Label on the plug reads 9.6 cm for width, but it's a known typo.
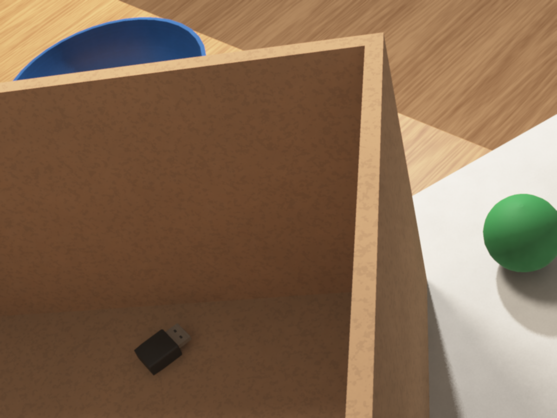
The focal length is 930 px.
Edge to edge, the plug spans 1.9 cm.
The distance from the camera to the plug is 52.1 cm.
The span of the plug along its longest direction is 3 cm.
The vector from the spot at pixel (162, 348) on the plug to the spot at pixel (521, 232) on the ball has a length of 20.6 cm.
